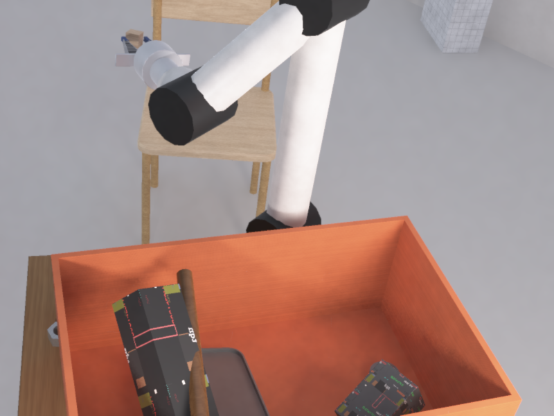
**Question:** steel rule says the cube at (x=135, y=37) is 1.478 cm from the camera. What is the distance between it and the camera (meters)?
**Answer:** I think there's been a mix-up: it looks like 1.478 m, not 1.478 cm.

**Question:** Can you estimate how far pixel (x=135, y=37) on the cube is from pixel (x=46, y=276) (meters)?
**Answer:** About 0.47 m

